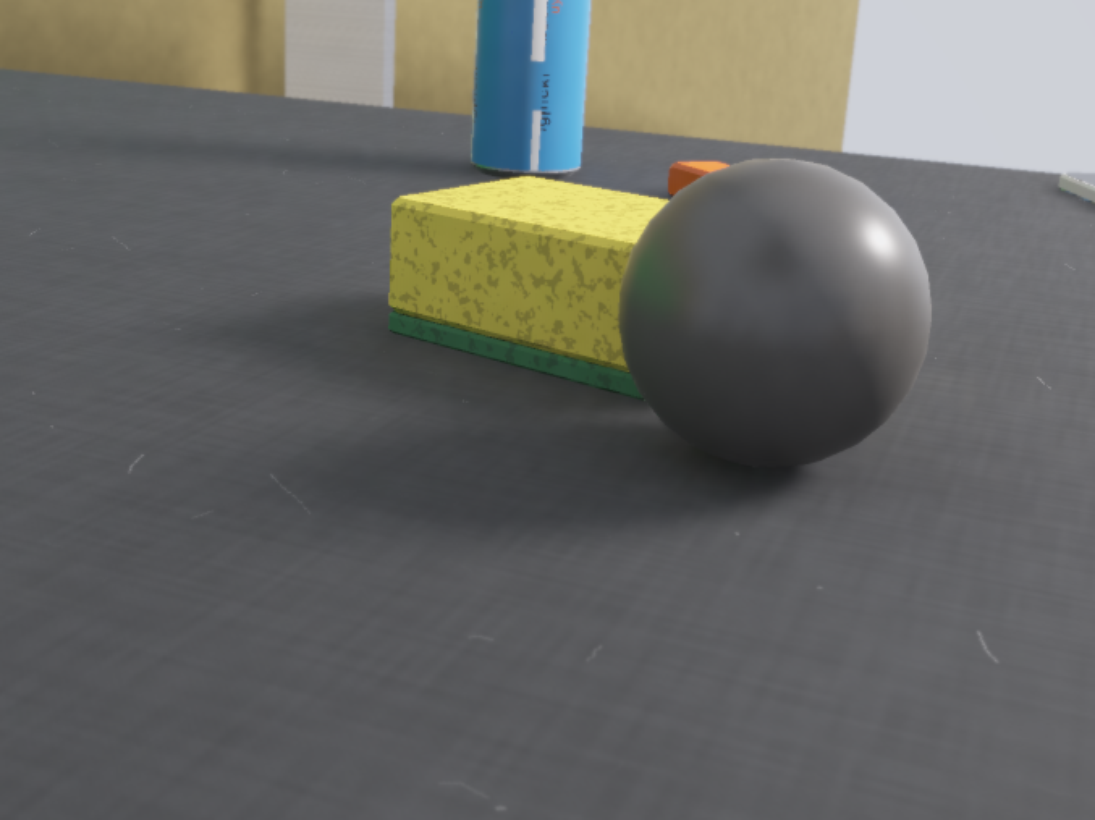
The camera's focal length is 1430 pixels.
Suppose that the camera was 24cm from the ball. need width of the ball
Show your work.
Distance from the camera = 24.0 cm (given)
Edges: (618, 312), (930, 312)
Size in pixels = 930 - 618 = 312 px
True size = distance from the camera × size in pixels / focal length = 24.0 × 312 / 1430 = 5.2 cm
